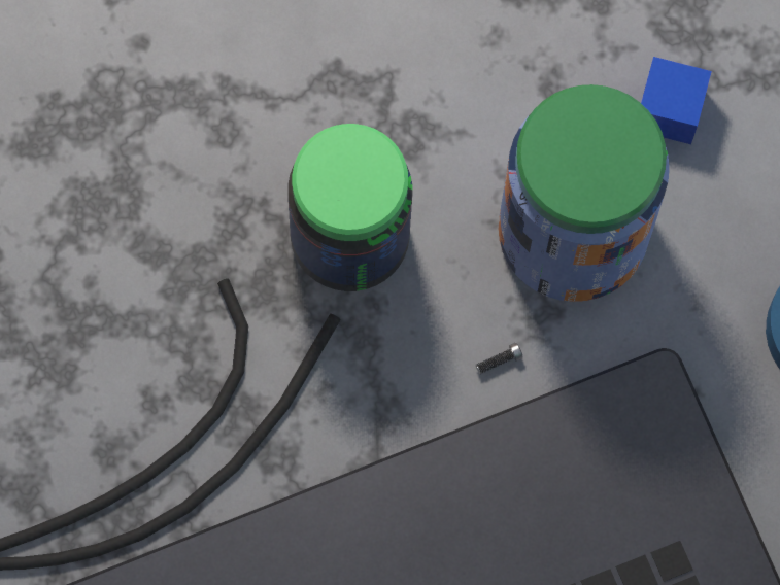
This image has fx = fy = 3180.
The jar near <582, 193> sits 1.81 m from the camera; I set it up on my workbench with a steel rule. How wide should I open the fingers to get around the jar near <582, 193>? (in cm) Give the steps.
Depth ~ 181.0 cm (as stated)
Edges: (507, 171), (657, 214)
Apparent size = sqrt((657 - 507)**2 + (214 - 171)**2) = 156 px
Actual size = depth * apparent size / focal length = 181.0 * 156 / 3180 = 8.9 cm
